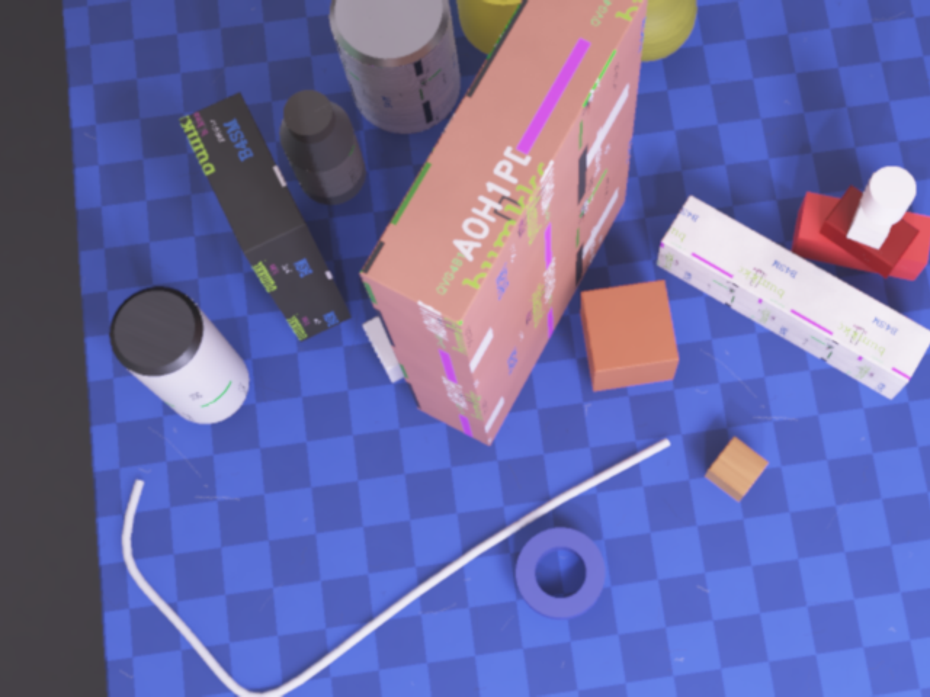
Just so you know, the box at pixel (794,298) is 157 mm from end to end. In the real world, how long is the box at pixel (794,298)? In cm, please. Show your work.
True span ≈ 15.7 cm (as stated)
So the length is 15.7 cm.
